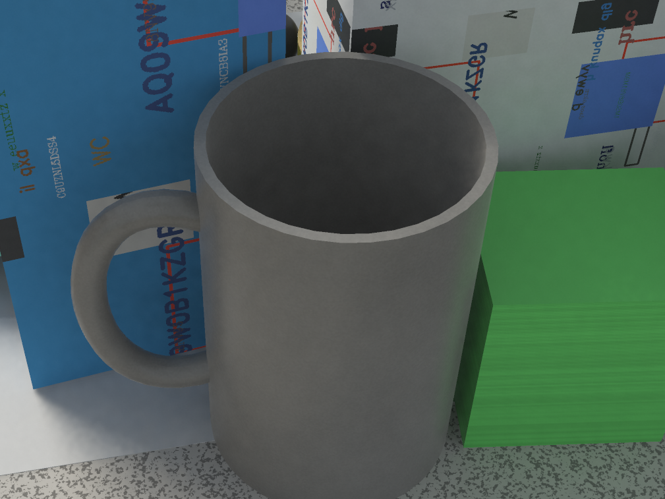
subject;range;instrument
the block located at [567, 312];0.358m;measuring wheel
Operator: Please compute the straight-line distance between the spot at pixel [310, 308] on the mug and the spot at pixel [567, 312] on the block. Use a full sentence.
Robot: Taking depth into account, the spot at pixel [310, 308] on the mug and the spot at pixel [567, 312] on the block are 0.093m apart.
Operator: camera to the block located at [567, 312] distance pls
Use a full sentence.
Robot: The z-distance from the camera to the block located at [567, 312] is 0.358m.
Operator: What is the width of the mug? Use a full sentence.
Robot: The mug measures 0.121m across.
